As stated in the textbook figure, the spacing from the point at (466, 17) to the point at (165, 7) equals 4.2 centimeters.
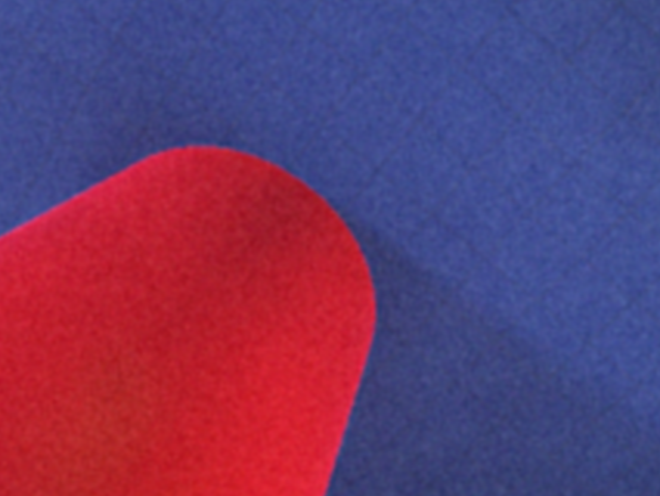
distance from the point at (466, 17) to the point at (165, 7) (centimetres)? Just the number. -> 4.2
